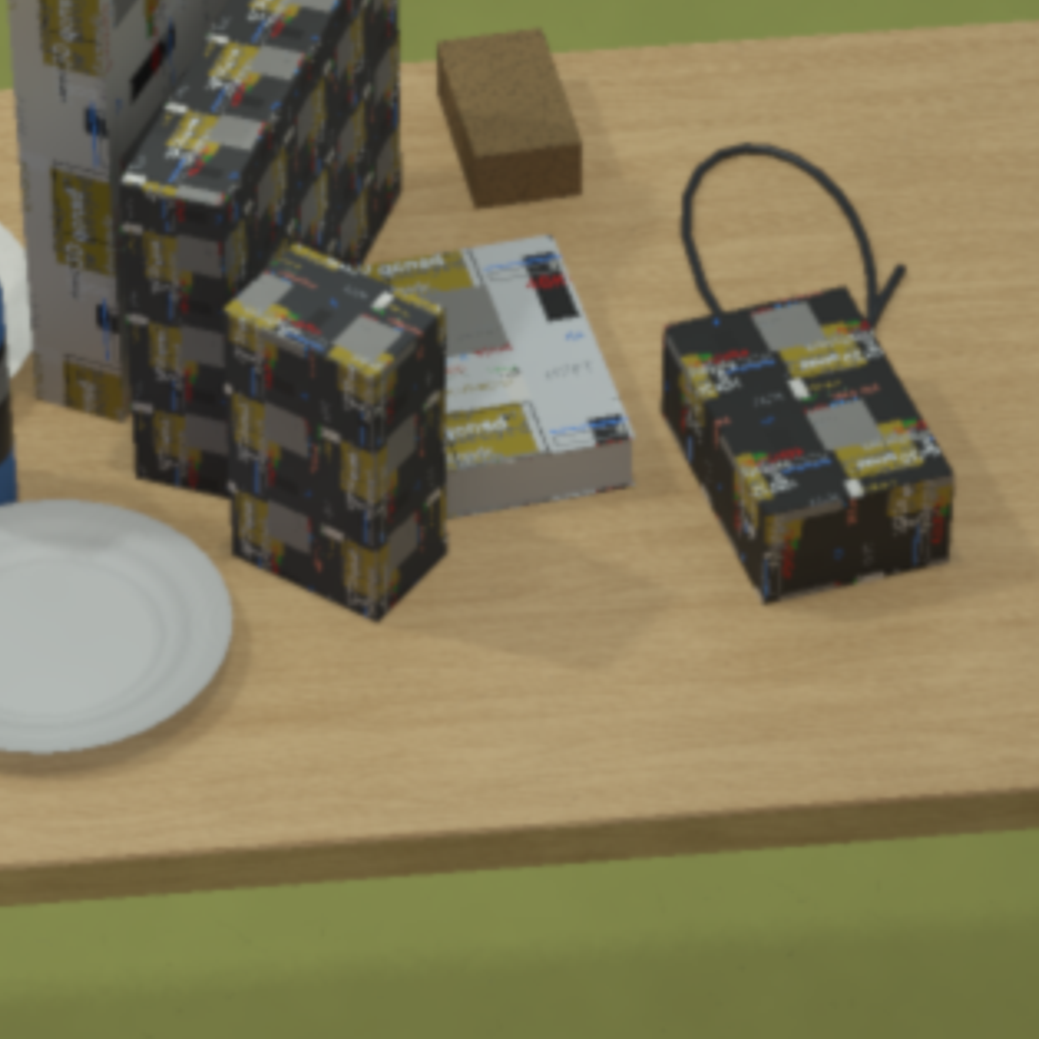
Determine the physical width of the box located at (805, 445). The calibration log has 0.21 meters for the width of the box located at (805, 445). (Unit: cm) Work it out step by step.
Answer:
Real size ≈ 21.0 cm (given)
Answer: 21.0 cm
